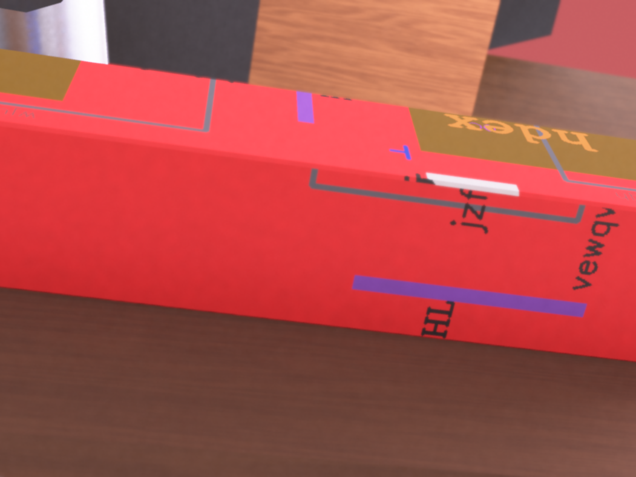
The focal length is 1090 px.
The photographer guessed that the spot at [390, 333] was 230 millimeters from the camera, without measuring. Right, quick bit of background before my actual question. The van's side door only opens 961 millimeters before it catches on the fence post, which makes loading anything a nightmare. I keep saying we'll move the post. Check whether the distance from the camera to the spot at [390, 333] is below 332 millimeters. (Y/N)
Y
